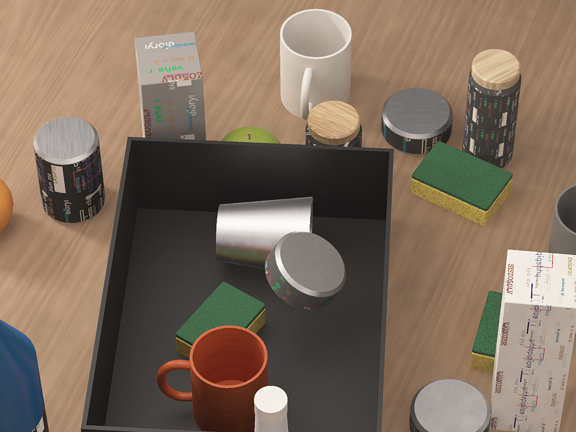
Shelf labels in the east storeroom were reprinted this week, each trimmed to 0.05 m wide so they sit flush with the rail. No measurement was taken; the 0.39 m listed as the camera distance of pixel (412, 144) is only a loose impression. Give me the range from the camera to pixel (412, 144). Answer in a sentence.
I'd say 2.43 m.
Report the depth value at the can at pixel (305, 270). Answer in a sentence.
It's 2.19 m away.
